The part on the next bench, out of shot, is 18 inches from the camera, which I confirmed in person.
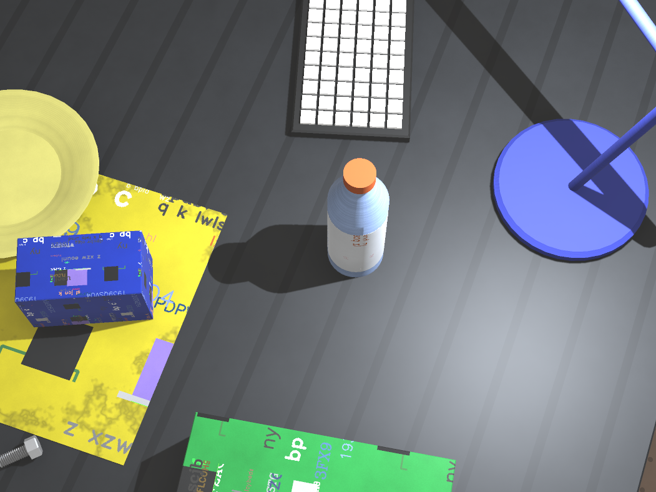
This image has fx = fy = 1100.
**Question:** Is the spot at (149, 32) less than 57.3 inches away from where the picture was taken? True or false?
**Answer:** true

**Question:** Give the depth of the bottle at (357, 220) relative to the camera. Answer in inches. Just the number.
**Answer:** 40.3

